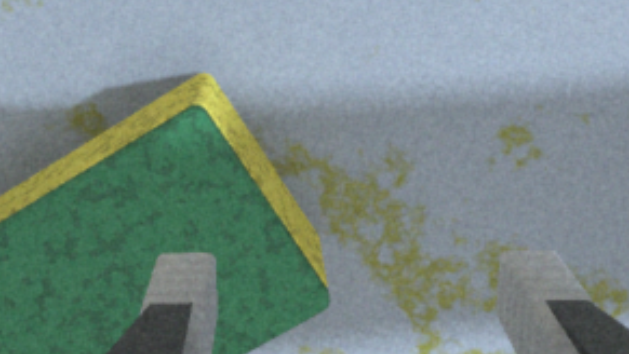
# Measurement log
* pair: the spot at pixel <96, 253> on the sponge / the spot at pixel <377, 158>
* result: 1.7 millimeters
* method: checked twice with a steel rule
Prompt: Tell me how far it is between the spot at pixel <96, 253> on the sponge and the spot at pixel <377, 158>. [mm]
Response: It looks closer to 83 millimeters, so I'd double-check that 1.7 millimeters.

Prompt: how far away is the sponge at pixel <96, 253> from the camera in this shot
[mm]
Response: 197 millimeters

